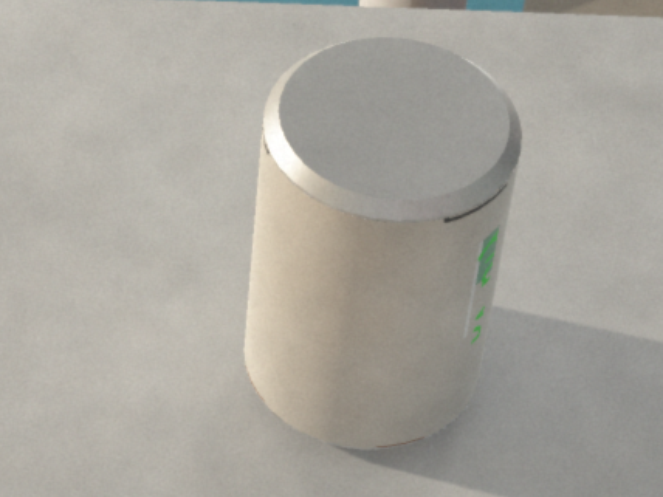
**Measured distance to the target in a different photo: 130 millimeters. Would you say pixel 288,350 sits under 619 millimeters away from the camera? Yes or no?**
No.

